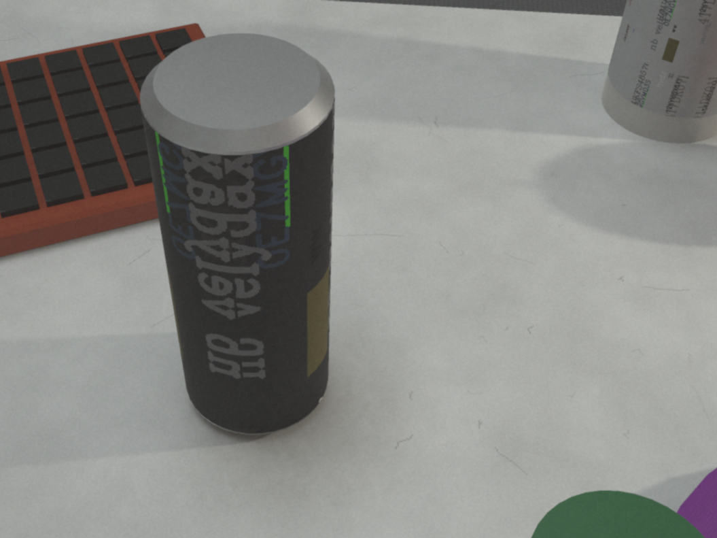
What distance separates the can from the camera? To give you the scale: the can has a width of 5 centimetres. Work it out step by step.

Actual span = 5.0 cm (your figure)
Endpoints: (161, 233), (331, 233)
Span in pixels = 331 - 161 = 170 px
Focal length ≈ 930 px
Depth = focal length × actual span / span in pixels = 930 × 5.0 / 170 = 27.4 cm
